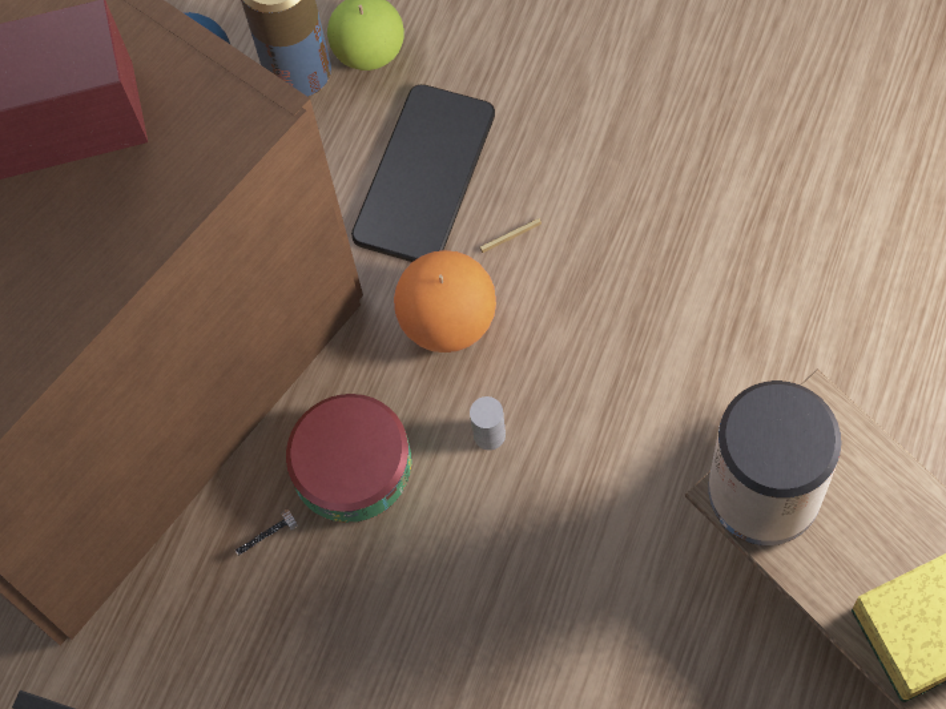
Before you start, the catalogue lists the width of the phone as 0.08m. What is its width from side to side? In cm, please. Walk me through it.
Physical size ~ 8.0 cm (as stated)
Answer: 8.0 cm
